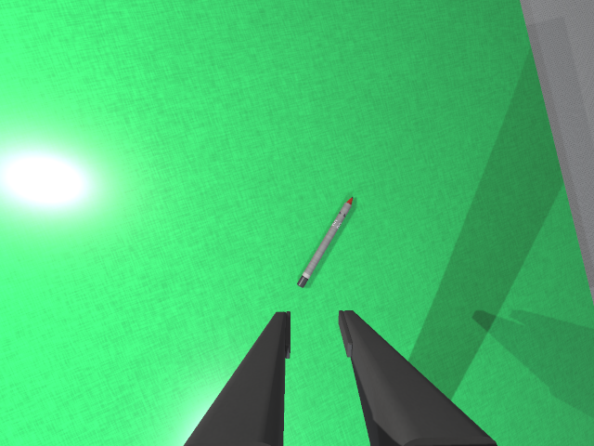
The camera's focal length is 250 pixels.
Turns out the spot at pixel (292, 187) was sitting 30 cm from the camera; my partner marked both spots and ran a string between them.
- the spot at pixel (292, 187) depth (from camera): 30 cm
